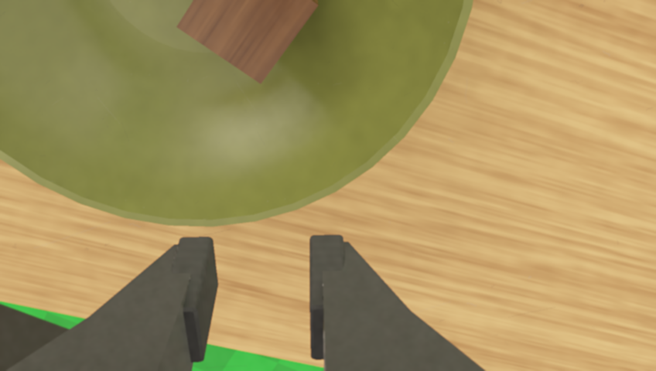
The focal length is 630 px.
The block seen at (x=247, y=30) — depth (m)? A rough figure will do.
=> 0.2
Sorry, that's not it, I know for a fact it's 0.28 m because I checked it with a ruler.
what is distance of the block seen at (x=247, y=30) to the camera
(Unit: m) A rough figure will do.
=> 0.28
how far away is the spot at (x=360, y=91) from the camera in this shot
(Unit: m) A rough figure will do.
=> 0.31
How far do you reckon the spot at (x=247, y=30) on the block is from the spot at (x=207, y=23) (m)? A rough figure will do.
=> 0.02
